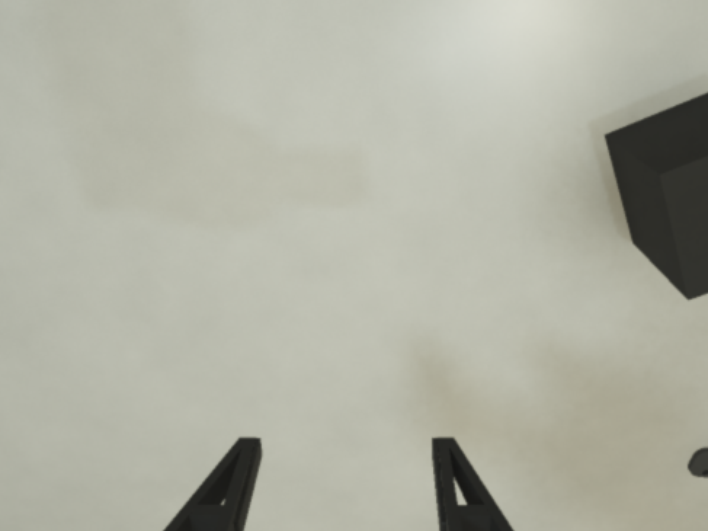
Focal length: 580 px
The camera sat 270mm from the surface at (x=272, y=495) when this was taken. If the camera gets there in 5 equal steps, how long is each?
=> 54mm
